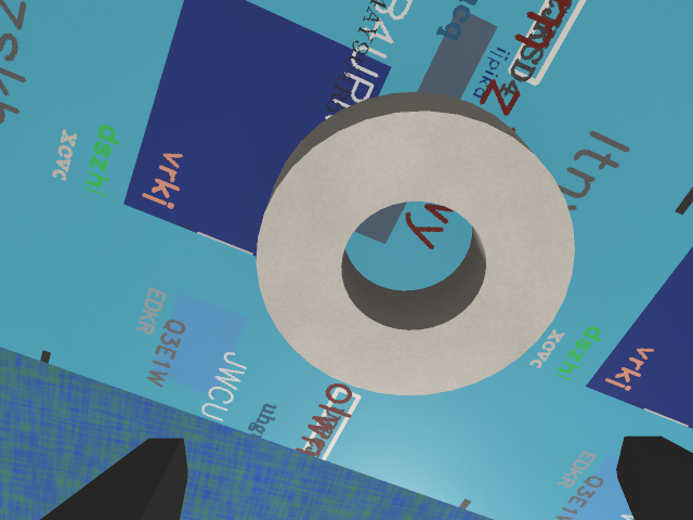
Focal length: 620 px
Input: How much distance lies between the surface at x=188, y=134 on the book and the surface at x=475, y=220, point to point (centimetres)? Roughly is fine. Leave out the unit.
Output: 7
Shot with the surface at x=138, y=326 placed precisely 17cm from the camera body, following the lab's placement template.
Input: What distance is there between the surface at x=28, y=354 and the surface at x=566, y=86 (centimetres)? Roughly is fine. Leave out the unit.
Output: 16
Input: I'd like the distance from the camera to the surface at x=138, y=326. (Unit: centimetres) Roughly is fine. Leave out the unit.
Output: 17
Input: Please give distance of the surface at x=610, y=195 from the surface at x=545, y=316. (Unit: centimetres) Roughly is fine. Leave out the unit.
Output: 3
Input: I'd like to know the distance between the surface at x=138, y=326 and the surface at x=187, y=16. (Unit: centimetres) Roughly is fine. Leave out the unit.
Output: 8
